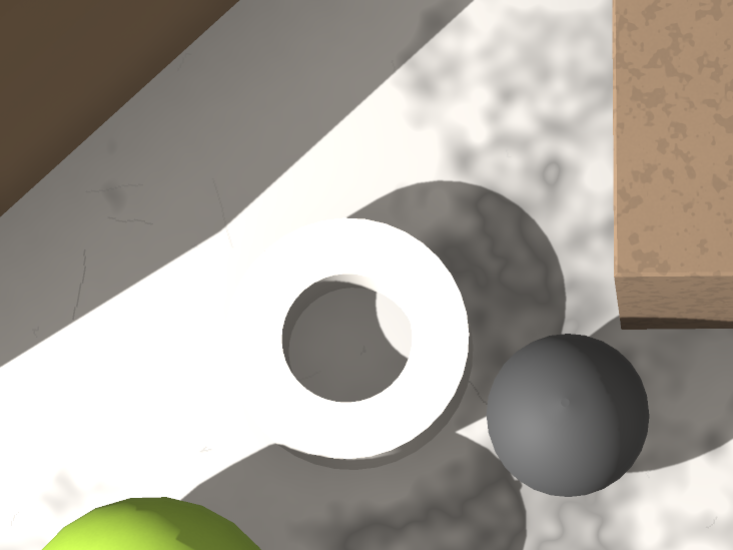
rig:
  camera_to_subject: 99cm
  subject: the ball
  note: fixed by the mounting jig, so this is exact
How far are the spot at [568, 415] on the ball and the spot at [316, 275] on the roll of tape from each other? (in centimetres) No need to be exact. around 6cm
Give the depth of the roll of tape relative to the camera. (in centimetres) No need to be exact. around 101cm
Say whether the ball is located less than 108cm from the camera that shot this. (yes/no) yes
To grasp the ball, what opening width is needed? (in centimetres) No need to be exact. around 3cm
